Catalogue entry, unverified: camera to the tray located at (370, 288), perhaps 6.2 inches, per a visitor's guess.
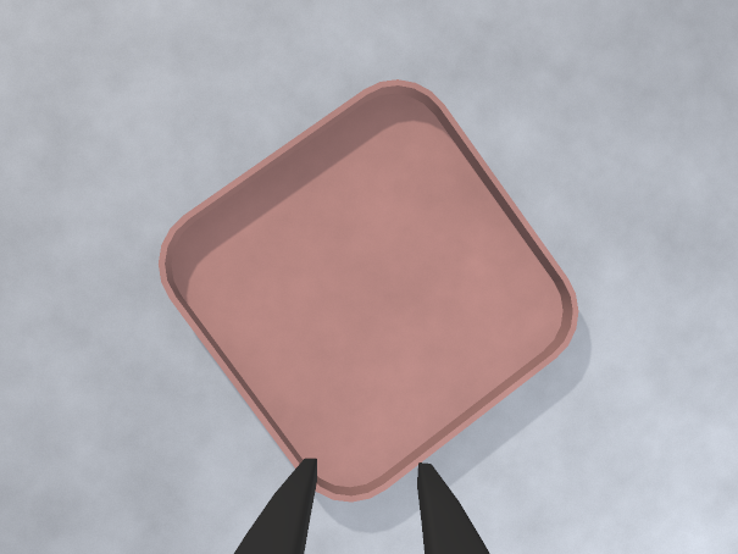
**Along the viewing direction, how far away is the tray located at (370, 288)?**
Around 14.1 inches.

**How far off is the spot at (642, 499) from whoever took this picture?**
Around 14.8 inches.

